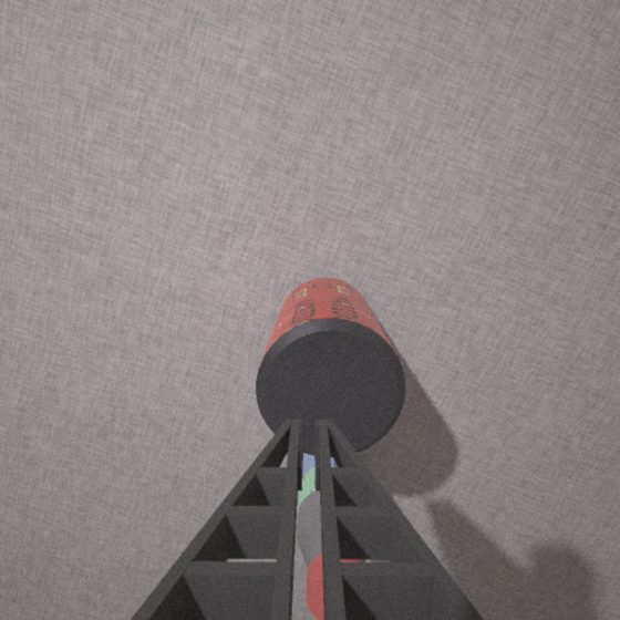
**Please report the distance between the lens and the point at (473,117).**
25.4 centimeters

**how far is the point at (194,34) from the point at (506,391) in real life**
32.6 centimeters

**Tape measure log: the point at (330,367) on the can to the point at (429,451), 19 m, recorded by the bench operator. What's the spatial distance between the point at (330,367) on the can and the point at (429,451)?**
I think there's been a mix-up: it looks like 19 centimeters, not 19 m.

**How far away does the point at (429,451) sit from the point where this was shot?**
31 centimeters

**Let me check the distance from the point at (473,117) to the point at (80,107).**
25.6 centimeters

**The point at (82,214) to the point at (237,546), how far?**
26.6 centimeters

